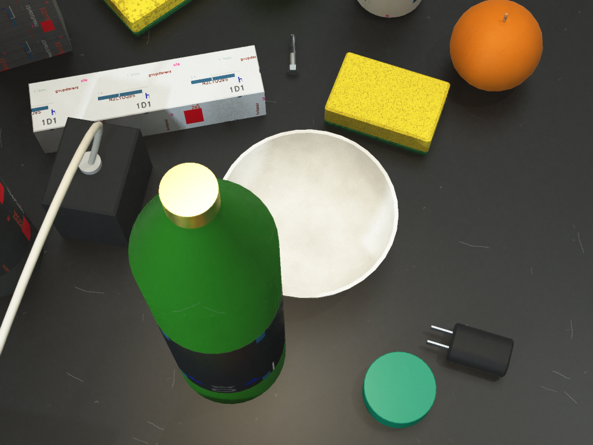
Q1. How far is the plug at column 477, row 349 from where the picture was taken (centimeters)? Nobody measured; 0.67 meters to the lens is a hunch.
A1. Its depth is about 73.8 cm.

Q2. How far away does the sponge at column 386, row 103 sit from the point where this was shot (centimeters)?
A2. About 81.5 cm from the camera.

